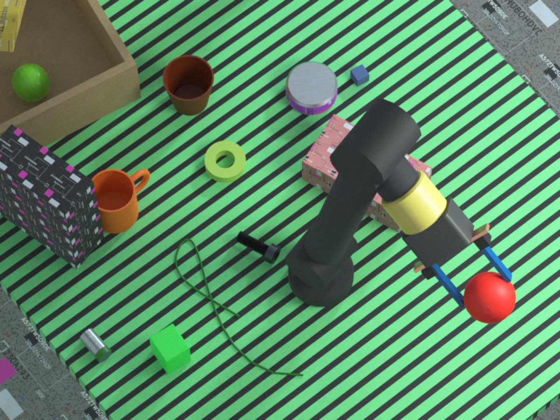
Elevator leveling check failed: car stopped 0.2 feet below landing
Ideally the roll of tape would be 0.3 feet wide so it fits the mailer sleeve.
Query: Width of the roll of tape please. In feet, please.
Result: 0.2 feet
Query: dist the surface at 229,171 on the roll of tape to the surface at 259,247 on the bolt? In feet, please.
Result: 0.5 feet
